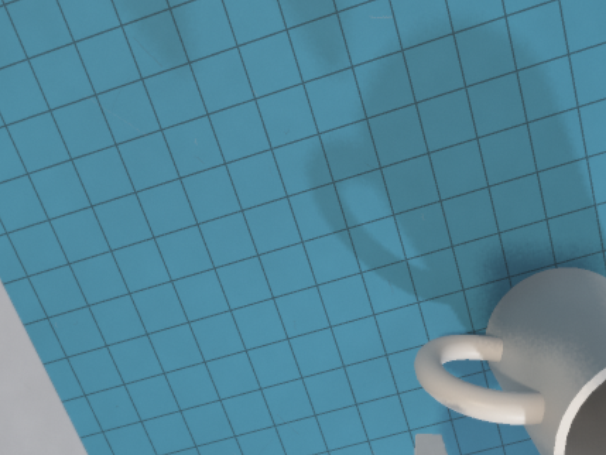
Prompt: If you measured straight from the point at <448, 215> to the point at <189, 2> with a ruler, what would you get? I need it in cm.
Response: 12.9 cm.

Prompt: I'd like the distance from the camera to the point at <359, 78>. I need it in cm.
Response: 19.9 cm.

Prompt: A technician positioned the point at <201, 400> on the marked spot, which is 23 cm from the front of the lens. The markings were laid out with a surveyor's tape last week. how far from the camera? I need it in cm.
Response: 23 cm.

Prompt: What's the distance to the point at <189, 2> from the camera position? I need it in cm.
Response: 20 cm.

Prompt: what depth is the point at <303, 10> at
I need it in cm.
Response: 19.7 cm.

